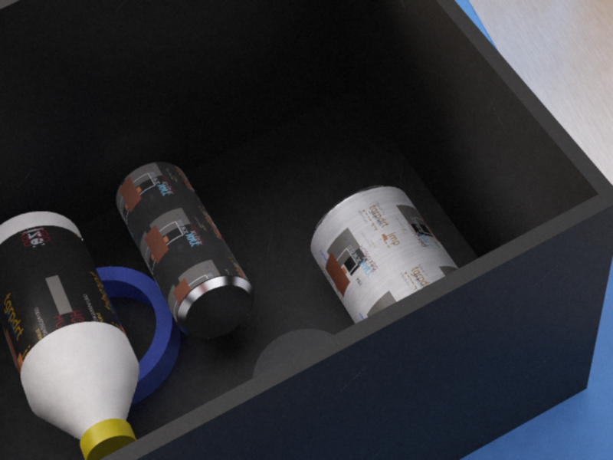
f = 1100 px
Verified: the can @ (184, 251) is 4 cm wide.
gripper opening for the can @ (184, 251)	4 cm.
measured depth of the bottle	50 cm.
